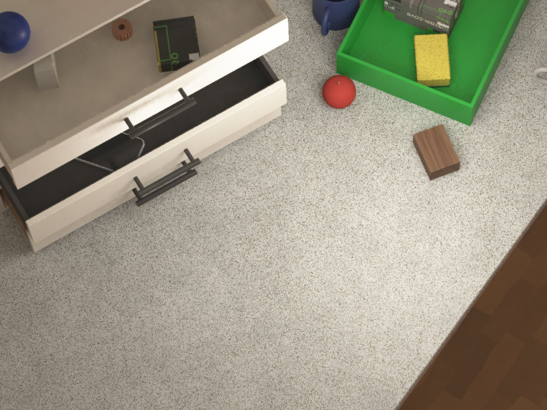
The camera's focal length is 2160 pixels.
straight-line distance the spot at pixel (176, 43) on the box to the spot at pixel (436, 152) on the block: 1.8 ft.
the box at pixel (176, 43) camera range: 11.4 ft.
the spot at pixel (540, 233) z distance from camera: 15.5 ft.
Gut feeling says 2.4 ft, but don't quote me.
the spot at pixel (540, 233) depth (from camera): 15.5 ft.
